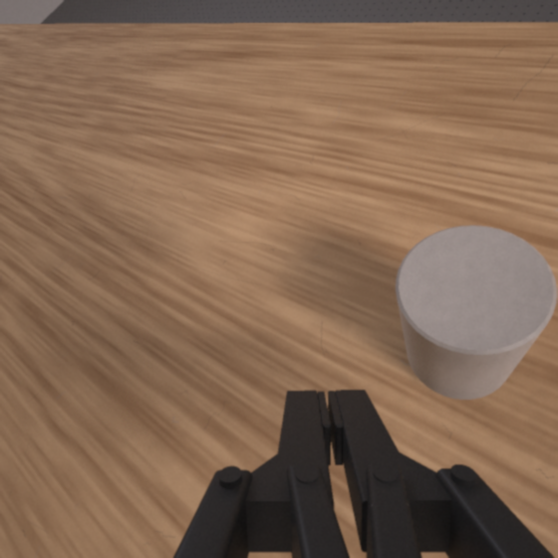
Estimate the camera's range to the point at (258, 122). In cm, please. About 28.7 cm.
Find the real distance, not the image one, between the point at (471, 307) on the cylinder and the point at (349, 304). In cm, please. 8.9 cm
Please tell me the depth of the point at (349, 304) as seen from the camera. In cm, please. Approximately 19.3 cm.
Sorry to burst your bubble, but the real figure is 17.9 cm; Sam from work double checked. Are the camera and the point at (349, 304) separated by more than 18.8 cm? nope
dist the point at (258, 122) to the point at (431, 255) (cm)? I get 19.9 cm.
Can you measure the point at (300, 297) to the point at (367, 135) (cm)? 11.1 cm
